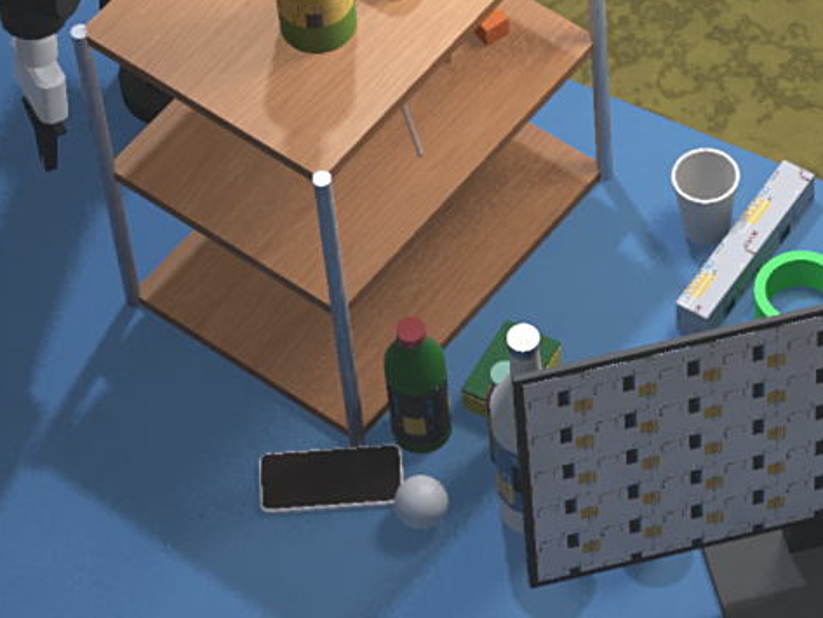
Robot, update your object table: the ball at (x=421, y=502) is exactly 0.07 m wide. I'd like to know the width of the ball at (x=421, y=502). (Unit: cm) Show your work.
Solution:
Real span ≈ 7.0 cm (from the question)
No estimate is needed, so the answer is 7.0 cm.
